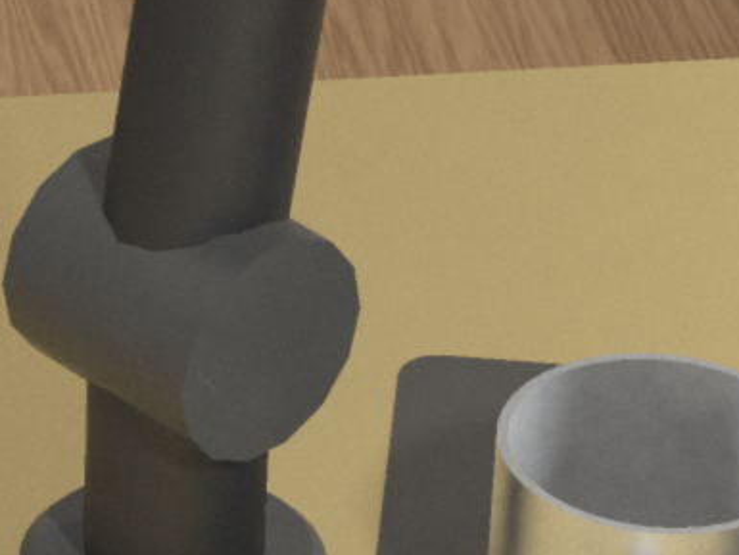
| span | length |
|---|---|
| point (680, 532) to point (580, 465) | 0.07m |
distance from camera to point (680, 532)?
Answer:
1.06m
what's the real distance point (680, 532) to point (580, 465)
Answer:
0.07m
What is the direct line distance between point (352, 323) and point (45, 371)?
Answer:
0.16m
